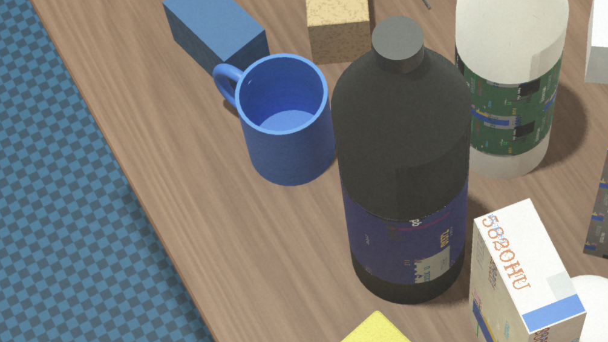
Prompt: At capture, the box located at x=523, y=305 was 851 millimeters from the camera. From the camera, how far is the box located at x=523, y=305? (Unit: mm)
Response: 851

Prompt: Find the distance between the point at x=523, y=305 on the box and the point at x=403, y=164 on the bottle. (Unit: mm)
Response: 116

